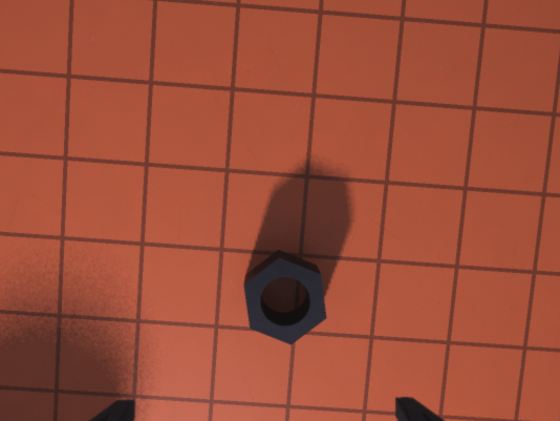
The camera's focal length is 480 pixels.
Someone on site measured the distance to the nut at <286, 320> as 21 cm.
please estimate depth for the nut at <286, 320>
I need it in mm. 210
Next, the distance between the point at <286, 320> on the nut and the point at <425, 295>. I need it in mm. 66
